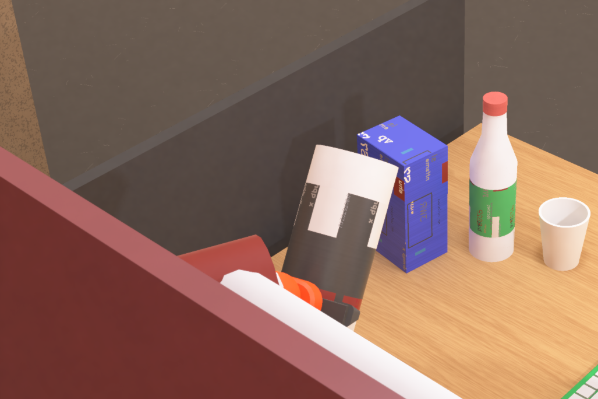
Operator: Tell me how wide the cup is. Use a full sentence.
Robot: In reality, the cup is 0.06 metres wide.
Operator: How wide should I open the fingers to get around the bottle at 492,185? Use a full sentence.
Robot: The width of the bottle at 492,185 is 0.06 metres.
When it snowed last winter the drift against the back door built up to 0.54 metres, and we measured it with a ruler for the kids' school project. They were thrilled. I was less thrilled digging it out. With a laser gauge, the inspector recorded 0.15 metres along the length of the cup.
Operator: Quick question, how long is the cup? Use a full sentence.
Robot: The overall length of the cup works out to 0.15 metres.
